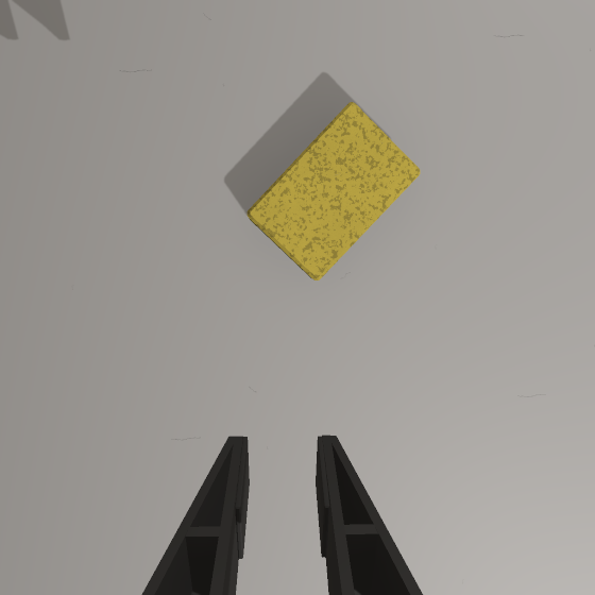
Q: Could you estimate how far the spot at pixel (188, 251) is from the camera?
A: 298 mm
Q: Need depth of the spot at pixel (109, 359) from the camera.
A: 302 mm
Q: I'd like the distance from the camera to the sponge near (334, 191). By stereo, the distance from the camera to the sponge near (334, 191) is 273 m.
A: I think there's been a mix-up: it looks like 273 mm, not 273 m.
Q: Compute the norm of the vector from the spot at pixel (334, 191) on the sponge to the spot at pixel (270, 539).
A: 244 mm
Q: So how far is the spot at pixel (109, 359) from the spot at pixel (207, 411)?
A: 74 mm
